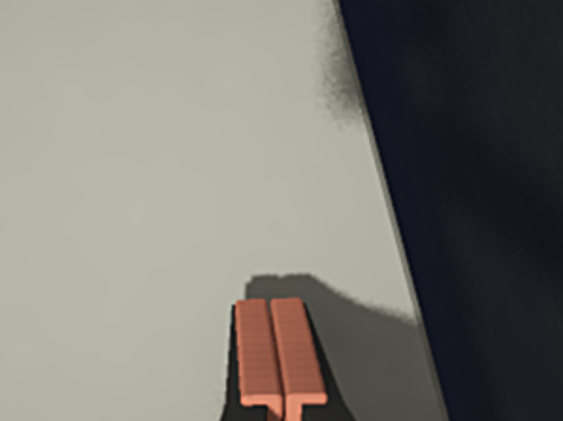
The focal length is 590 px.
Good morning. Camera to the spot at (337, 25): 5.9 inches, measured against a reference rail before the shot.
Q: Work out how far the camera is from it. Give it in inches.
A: 5.9 inches.
